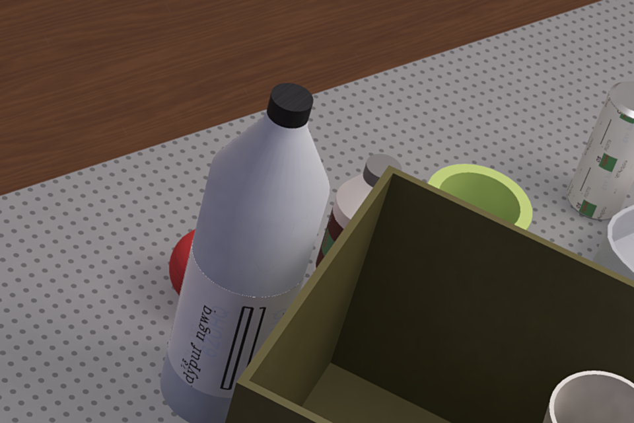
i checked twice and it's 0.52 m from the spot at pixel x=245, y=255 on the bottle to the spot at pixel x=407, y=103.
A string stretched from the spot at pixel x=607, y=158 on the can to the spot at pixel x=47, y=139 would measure 1.25 m.
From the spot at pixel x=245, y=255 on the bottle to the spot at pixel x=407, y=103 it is 0.52 m.
